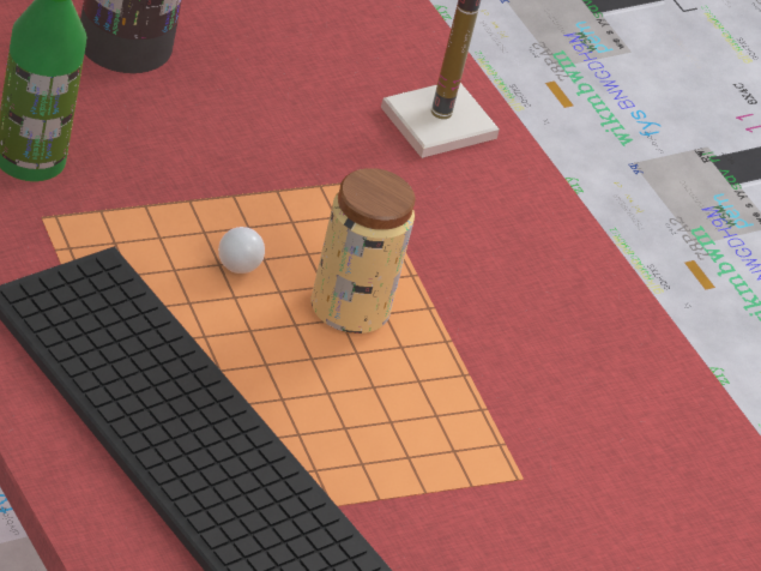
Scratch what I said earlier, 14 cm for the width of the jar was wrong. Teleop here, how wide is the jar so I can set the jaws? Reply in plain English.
Around 7 cm across.
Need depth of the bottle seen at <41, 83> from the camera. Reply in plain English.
Roughly 318 cm from the viewpoint.
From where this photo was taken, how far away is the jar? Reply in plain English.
It's about 310 cm away.
